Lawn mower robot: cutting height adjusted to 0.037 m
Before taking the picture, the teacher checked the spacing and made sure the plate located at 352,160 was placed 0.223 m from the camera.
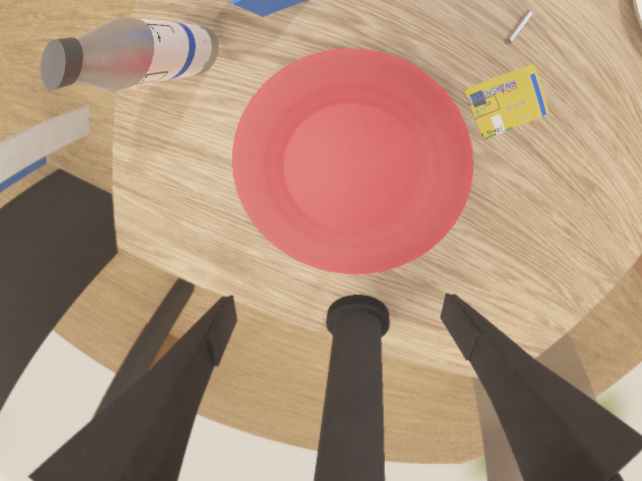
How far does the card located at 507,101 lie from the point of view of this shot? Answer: About 0.173 m.
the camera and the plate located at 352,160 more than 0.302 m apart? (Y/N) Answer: N.
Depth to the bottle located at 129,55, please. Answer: About 0.1 m.
